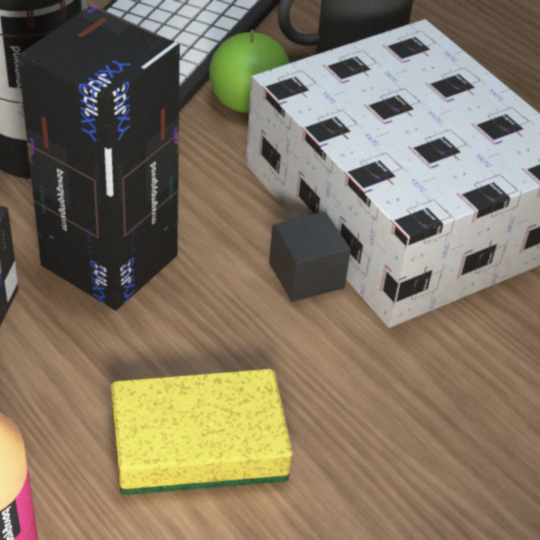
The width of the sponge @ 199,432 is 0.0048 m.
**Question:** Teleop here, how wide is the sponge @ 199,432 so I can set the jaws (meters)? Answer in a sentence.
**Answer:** About 0.072 m, going by the photo. Is 0.0048 m a typo?

